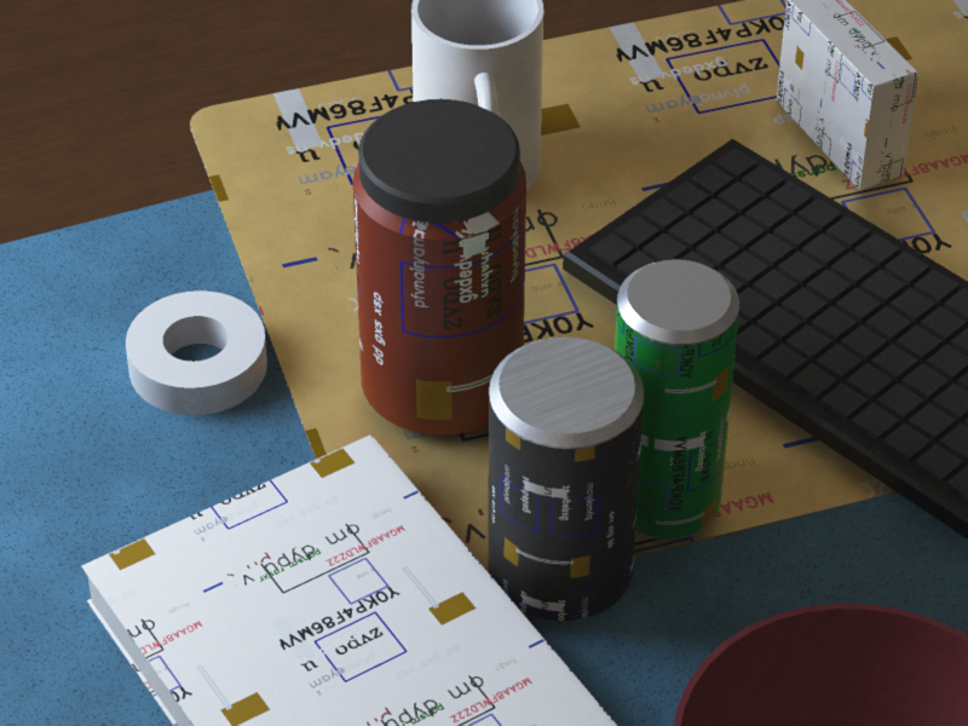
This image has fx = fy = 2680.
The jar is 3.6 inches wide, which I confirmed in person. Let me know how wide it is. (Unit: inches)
3.6

